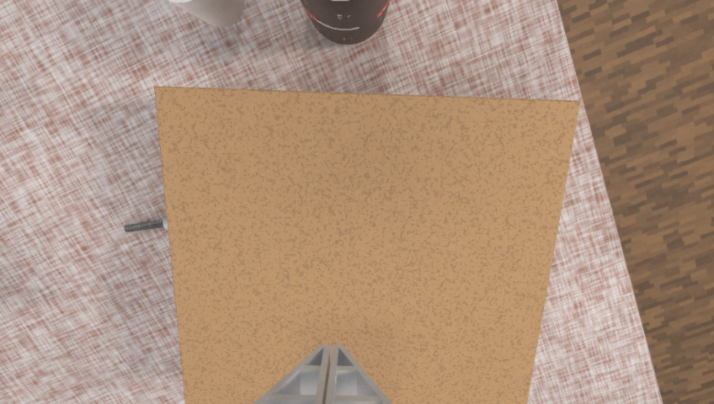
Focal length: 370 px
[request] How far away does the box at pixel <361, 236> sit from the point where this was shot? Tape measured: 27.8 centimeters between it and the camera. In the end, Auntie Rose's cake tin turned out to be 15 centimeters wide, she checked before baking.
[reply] 27.8 centimeters
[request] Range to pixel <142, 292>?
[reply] roughly 39.2 centimeters
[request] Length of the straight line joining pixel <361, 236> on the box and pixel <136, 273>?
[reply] roughly 26.1 centimeters
